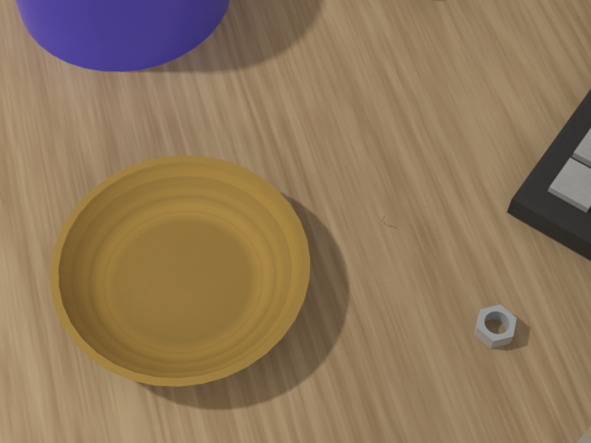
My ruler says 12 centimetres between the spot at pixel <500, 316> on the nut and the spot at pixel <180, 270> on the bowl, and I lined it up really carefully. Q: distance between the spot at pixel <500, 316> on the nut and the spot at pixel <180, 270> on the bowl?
12 centimetres
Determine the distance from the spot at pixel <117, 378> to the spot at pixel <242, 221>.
7.6 centimetres
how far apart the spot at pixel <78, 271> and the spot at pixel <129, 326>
2.8 centimetres
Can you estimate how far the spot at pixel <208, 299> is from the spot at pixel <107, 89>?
11.1 centimetres
